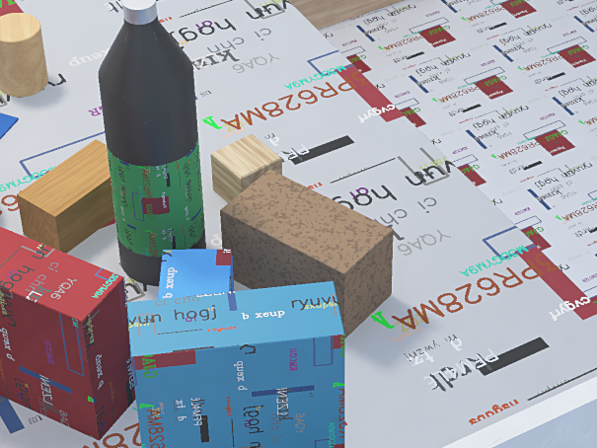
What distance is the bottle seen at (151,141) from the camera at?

Approximately 1.5 m.

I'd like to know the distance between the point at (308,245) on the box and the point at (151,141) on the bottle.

Somewhere around 0.2 m.

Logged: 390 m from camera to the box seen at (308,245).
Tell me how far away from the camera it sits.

390 m can't be right. It looks like about 1.6 m.

